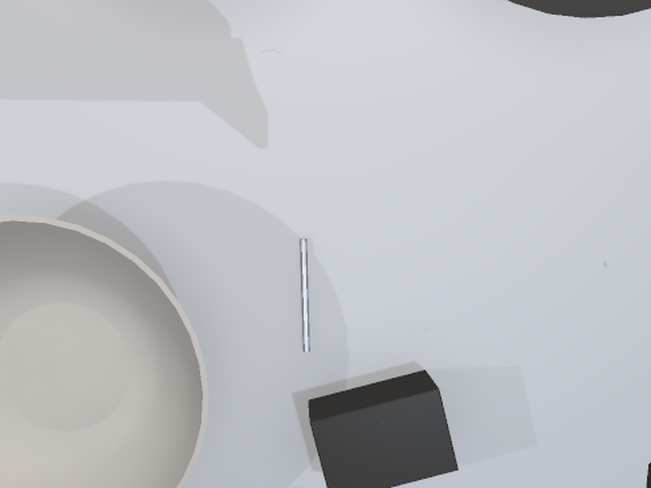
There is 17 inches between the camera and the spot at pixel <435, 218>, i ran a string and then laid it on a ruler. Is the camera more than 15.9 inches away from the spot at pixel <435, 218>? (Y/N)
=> Y
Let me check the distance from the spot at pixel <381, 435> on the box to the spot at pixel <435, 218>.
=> 6 inches
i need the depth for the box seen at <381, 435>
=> 15.7 inches
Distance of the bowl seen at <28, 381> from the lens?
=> 16.6 inches
